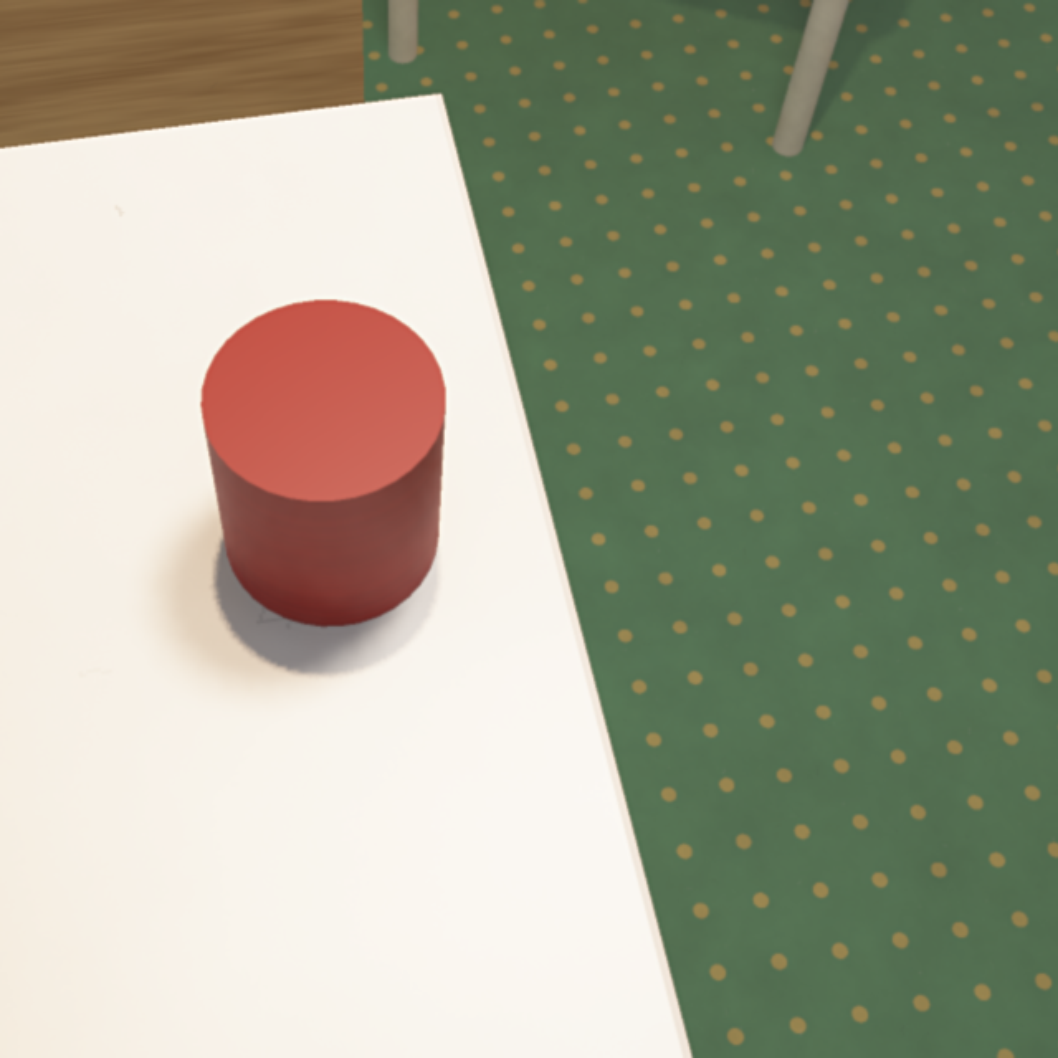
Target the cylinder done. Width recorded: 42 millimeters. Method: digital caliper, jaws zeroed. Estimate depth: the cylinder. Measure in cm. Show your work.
Actual size: about 4.2 cm (your figure)
Edges: (210, 462), (442, 462)
Size in pixels = 442 - 210 = 232 px
Focal length: about 1570 px
Distance from the camera = focal length * actual size / size in pixels = 1570 * 4.2 / 232 = 28.4 cm
